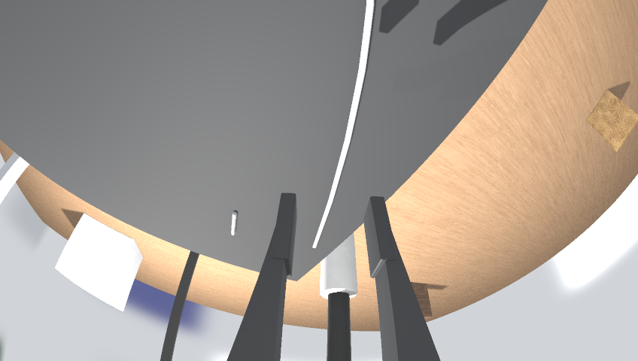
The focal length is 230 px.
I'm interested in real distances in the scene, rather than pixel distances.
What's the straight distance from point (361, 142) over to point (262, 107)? Approx. 4 inches.
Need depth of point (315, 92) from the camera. Approx. 7.4 inches.
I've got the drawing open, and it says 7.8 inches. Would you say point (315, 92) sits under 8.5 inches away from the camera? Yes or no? Yes.
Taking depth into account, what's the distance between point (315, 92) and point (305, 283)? Approx. 91.3 inches.
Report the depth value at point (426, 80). Approx. 7.1 inches.
